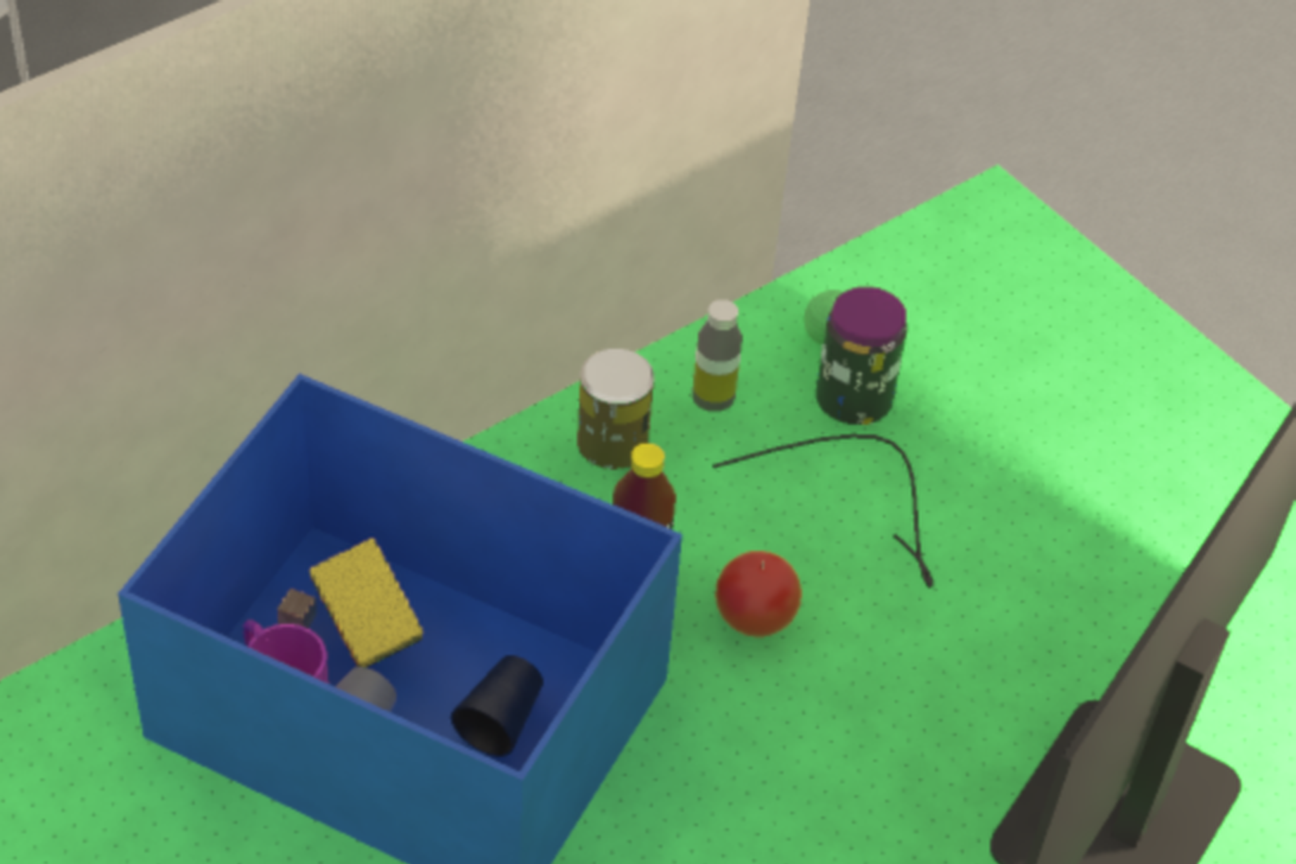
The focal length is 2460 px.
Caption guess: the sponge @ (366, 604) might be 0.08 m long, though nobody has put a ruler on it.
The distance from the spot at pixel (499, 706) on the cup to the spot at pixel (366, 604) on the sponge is 0.16 m.
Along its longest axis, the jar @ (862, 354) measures 0.15 m.
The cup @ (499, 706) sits 2.26 m from the camera.
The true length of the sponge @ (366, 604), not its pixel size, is 0.11 m.
